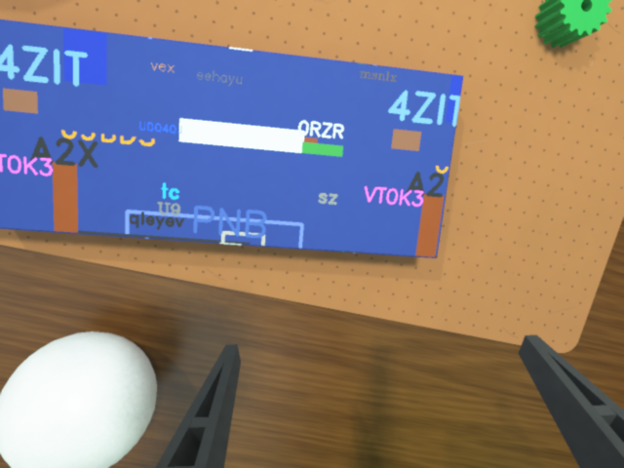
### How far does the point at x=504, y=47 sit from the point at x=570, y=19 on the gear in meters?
0.03 m

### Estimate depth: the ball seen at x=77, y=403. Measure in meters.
0.151 m

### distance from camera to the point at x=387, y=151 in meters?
0.175 m

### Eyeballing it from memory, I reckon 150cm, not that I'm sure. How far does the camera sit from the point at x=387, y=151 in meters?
0.175 m

